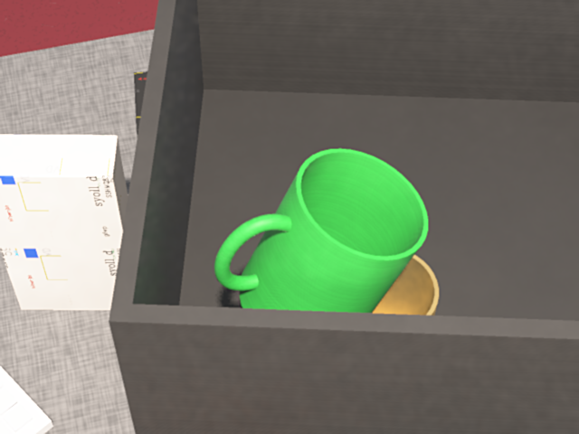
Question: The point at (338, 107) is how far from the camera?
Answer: 104.4cm or so.

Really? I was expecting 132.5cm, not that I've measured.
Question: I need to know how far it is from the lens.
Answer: Close to 104.4cm.

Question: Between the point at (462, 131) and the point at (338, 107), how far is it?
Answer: They're about 11.8cm apart.

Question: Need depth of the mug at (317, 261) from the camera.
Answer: Its depth is about 67.9cm.

